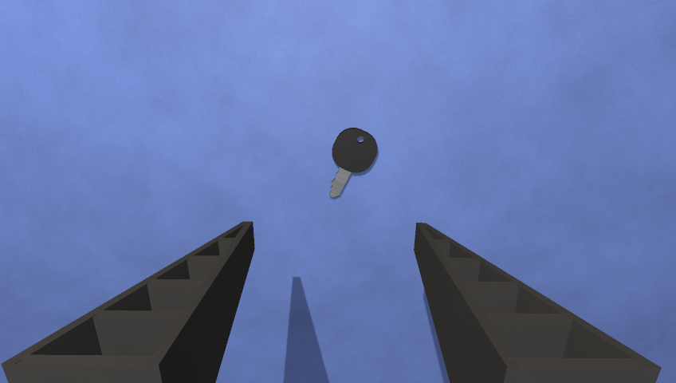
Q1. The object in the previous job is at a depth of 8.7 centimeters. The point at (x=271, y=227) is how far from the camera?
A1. 23.7 centimeters

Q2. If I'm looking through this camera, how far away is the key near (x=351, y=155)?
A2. 21.7 centimeters

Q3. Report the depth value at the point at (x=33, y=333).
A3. 26.8 centimeters

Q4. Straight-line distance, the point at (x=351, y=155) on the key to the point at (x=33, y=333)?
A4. 24.7 centimeters

